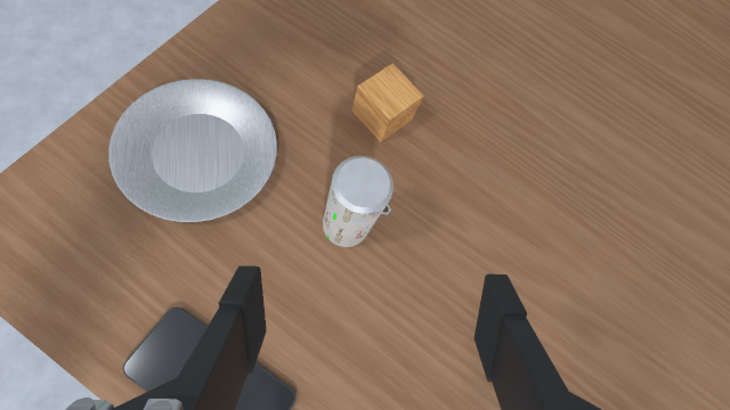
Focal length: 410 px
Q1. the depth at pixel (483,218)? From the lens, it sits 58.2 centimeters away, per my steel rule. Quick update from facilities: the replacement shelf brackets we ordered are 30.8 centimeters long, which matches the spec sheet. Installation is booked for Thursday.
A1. 58.2 centimeters

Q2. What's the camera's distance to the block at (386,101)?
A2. 54.2 centimeters

